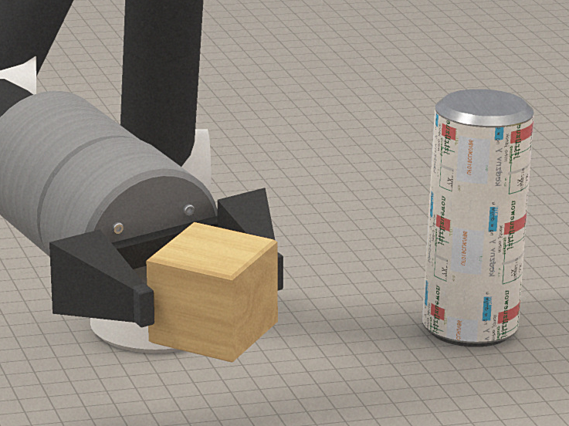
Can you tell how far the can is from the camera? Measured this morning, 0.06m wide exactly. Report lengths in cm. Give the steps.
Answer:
True size ≈ 6.0 cm (your figure)
Edges: (428, 214), (525, 221)
Apparent size = √((525 - 428)² + (221 - 214)²) = 97 px
Focal length ≈ 2830 px
Depth = focal length × true size / apparent size = 2830 × 6.0 / 97 = 175.1 cm
